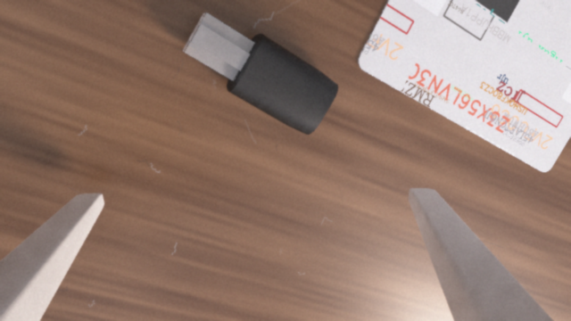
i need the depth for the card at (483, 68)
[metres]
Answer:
0.159 meters
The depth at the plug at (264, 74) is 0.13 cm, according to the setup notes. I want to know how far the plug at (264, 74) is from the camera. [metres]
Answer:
That 0.13 cm doesn't fit this picture. I'd estimate 0.129 meters.
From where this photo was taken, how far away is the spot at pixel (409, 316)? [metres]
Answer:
0.18 meters
